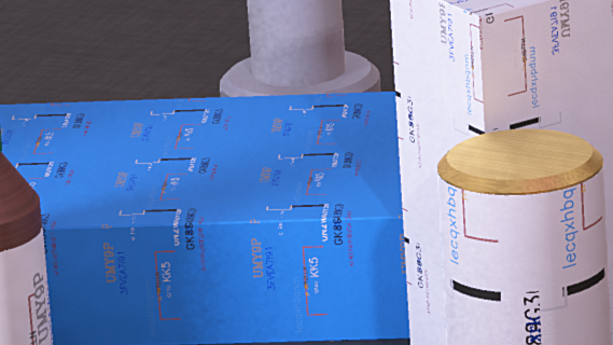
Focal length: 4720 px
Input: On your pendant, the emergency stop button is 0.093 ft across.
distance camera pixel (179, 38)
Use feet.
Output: 8 ft
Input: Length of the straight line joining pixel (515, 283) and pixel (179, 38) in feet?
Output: 2 ft
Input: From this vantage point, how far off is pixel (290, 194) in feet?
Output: 7 ft
